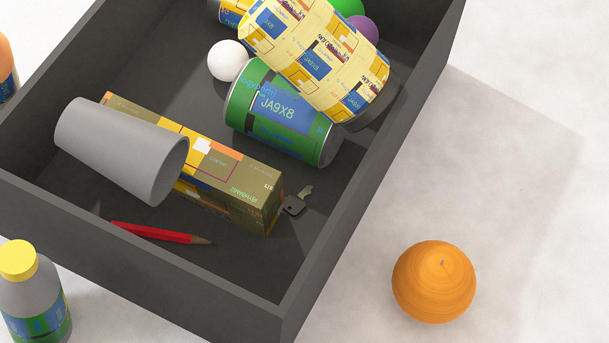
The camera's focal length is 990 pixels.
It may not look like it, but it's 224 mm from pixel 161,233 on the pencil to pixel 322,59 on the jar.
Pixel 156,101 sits 1009 mm from the camera.
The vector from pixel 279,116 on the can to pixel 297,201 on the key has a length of 86 mm.
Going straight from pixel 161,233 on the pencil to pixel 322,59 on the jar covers 224 mm.
